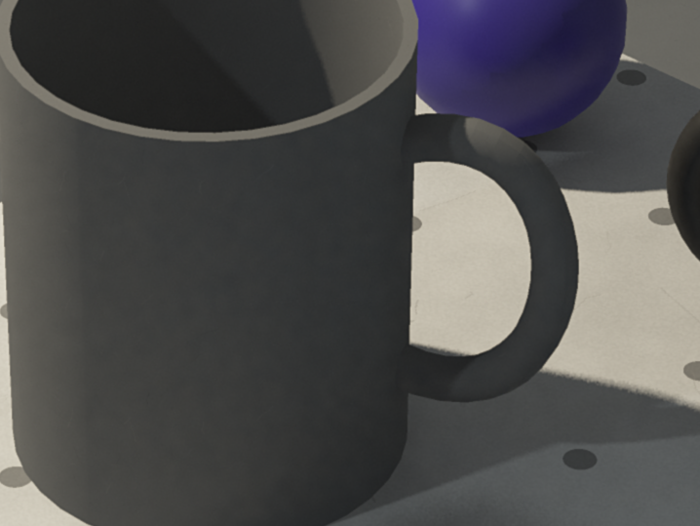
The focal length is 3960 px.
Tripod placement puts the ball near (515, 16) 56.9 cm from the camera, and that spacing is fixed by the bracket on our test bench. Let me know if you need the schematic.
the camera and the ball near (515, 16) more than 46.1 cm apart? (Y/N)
Y
